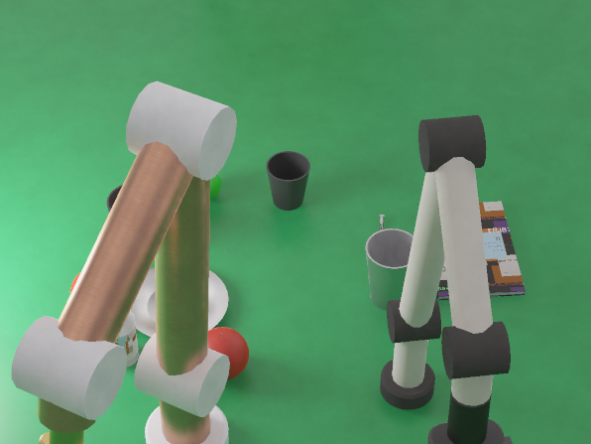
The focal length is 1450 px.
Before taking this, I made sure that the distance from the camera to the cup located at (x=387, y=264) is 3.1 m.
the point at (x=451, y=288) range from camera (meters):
2.26
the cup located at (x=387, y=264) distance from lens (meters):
3.1
